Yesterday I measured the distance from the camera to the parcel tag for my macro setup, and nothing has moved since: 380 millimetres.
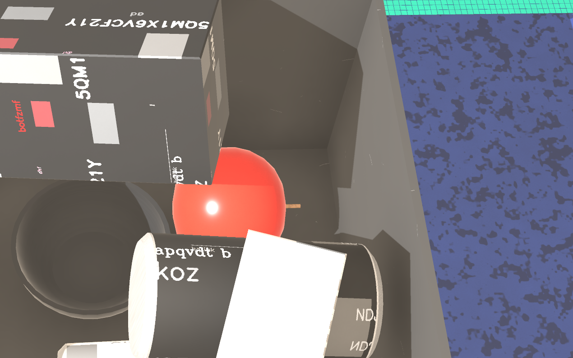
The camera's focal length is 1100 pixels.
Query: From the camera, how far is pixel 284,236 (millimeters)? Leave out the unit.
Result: 732
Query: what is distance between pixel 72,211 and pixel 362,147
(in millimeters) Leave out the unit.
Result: 190
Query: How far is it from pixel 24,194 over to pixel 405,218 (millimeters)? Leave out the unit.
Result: 276
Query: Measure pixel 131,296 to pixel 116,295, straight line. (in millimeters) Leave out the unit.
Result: 120
